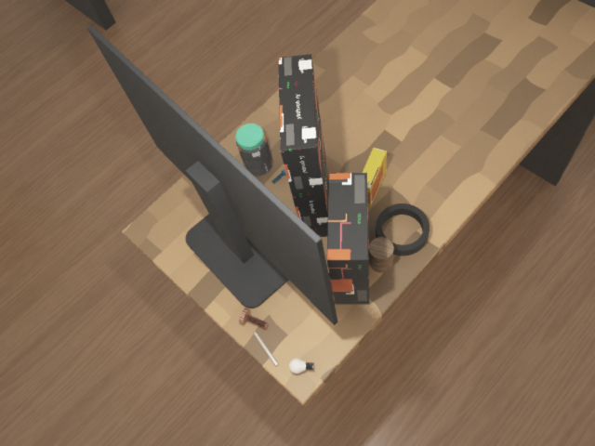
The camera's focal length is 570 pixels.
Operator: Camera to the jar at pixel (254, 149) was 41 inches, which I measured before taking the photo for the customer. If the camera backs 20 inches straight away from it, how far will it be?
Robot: 61 inches.
